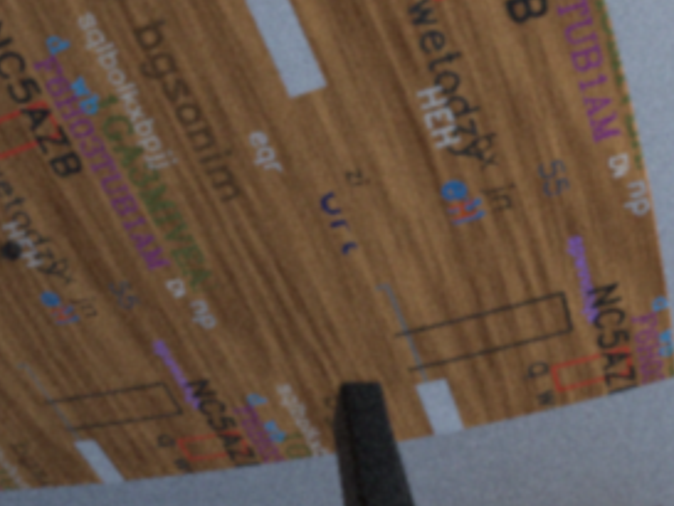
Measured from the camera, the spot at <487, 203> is 47.2 centimetres away.
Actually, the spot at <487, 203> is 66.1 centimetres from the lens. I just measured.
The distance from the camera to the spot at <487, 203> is 66.1 centimetres.
